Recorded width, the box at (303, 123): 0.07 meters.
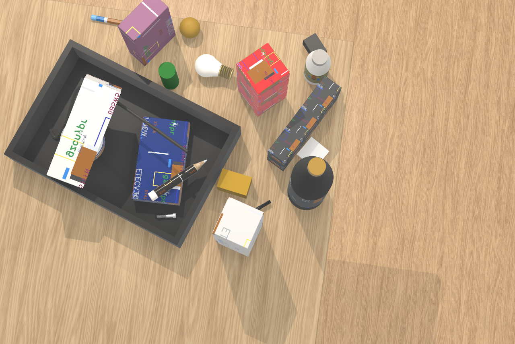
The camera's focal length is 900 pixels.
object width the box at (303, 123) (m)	0.07
